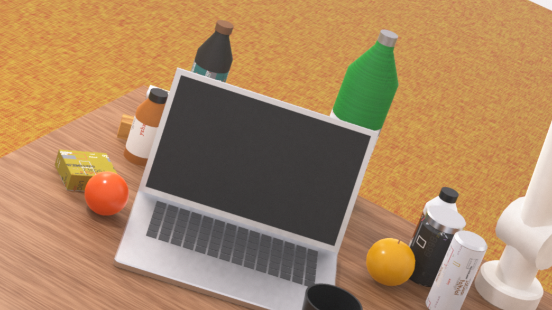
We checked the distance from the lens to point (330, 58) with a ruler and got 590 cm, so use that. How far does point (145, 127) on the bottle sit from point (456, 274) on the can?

60 cm

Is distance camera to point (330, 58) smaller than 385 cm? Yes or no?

no

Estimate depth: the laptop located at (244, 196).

249 cm

